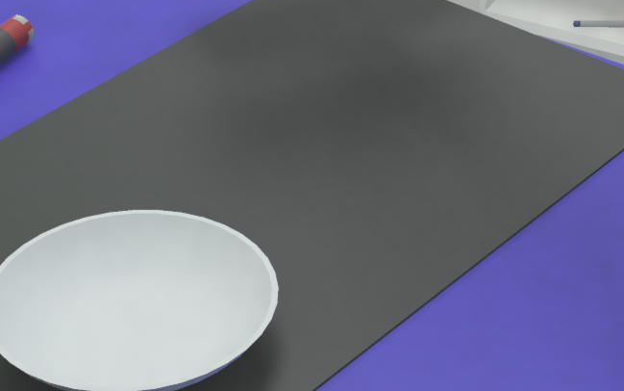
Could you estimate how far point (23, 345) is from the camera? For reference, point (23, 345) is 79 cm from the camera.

79 cm.

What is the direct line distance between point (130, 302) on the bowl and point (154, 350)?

Roughly 3.5 cm.

